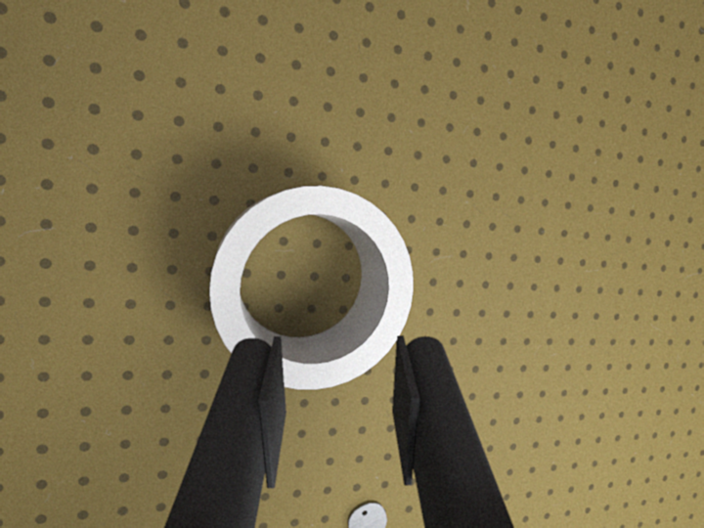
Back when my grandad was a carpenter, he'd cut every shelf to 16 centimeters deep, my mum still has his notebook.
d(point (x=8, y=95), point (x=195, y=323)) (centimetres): 14.4
